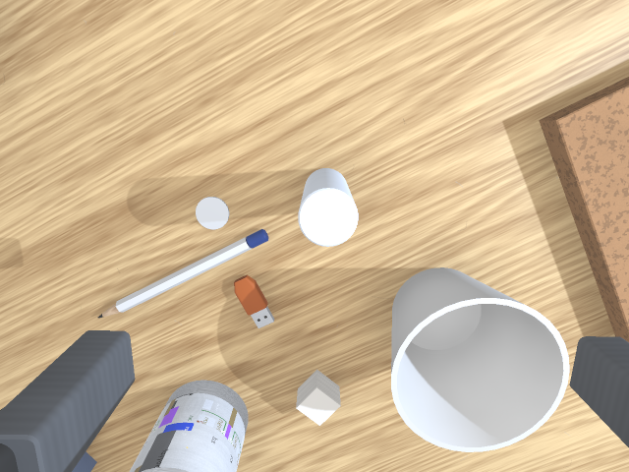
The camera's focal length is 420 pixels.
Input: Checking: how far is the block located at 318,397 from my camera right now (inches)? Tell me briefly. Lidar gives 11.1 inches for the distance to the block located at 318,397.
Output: No need to estimate: it's 11.1 inches.
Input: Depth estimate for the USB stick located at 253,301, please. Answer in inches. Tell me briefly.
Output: That's 10.9 inches.
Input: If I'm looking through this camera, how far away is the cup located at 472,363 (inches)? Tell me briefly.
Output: It's 10.7 inches away.
